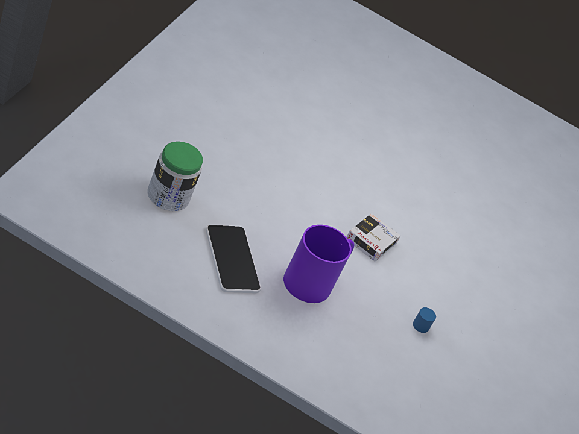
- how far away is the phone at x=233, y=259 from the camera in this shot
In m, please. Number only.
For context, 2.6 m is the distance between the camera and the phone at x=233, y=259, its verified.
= 2.6
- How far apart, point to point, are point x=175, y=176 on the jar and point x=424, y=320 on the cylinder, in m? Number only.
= 0.52
